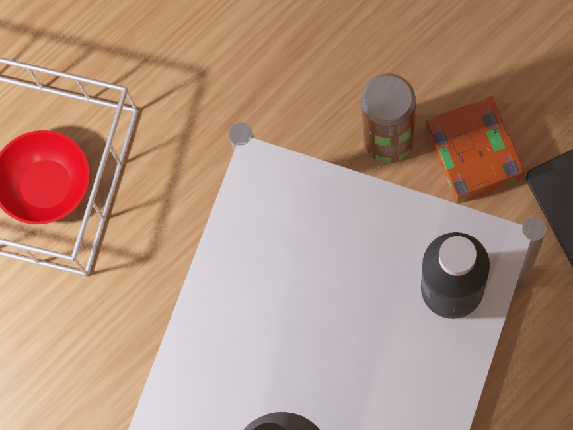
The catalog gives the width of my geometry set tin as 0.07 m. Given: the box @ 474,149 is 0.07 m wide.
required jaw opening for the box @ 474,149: 0.07 m.
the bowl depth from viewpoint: 1.5 m.
